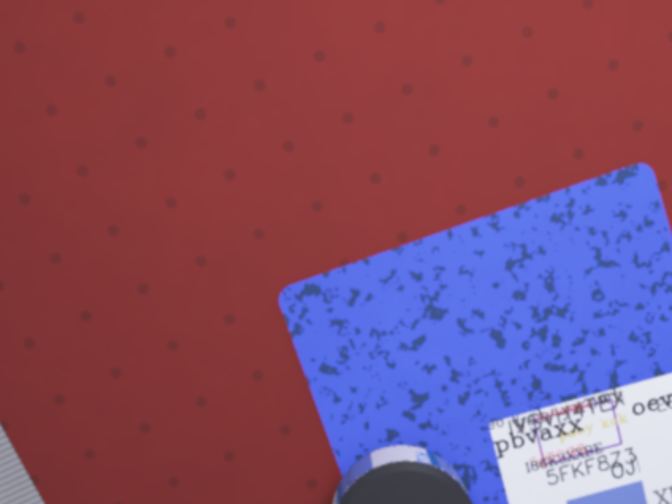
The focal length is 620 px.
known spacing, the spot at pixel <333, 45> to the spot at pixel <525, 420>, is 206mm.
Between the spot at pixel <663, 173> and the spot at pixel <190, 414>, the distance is 261mm.
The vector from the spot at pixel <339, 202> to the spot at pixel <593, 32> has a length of 144mm.
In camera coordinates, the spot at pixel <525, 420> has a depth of 304mm.
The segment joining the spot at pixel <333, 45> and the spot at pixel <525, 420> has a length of 206mm.
